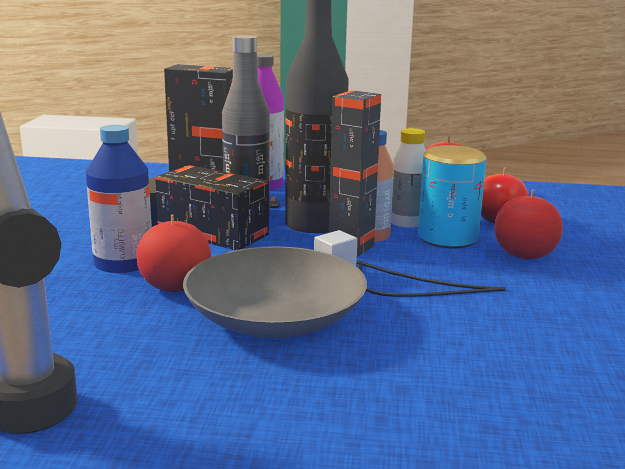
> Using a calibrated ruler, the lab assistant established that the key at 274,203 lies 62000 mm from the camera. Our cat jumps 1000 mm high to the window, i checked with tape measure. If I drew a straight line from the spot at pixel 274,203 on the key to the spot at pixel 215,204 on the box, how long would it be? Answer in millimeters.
170 mm.
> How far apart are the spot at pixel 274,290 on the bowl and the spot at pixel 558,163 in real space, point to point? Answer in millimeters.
3425 mm.
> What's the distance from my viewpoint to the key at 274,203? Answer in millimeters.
It looks closer to 1091 mm, so I'd double-check that 62000 mm.
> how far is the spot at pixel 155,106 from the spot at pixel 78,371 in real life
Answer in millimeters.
2770 mm.
